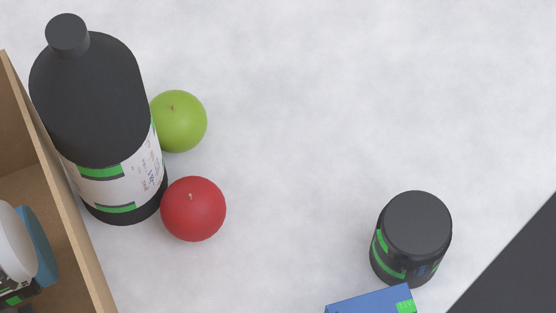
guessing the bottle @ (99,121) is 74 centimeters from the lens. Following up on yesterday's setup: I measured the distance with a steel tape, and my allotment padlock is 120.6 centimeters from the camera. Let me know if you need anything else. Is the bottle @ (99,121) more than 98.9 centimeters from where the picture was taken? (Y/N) N
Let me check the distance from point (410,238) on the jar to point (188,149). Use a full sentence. A straight line from point (410,238) on the jar to point (188,149) would be 24.8 centimeters long.
